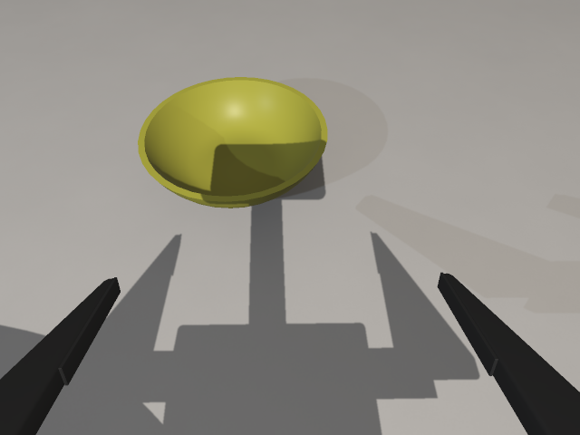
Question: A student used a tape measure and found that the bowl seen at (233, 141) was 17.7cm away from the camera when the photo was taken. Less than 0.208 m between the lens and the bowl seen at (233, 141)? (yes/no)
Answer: Yes.

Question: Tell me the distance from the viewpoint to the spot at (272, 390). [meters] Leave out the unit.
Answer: 0.115

